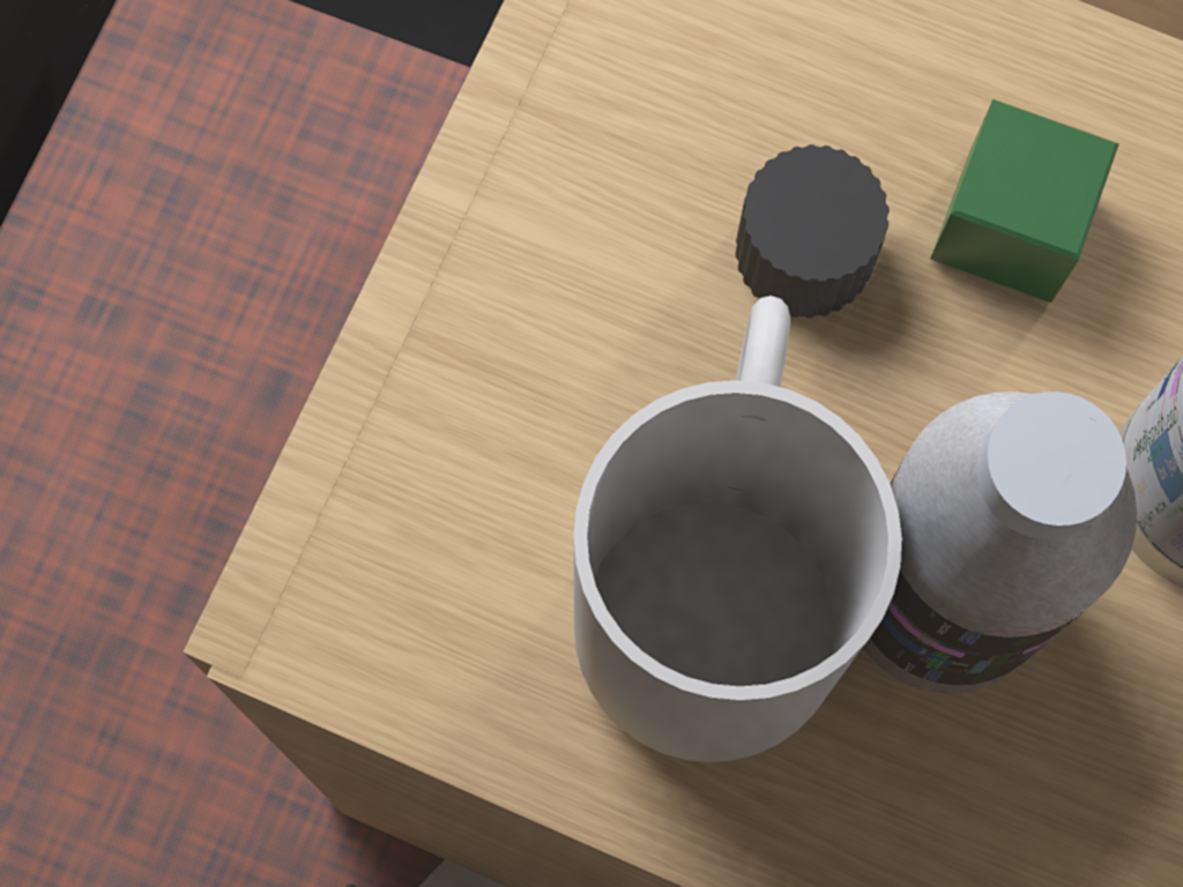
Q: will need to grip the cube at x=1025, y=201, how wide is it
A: 38 millimeters
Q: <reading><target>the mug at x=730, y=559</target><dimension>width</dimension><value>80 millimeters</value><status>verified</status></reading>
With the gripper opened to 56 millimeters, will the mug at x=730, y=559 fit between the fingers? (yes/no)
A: No
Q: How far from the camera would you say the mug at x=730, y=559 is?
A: 624 millimeters
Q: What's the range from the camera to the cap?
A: 621 millimeters
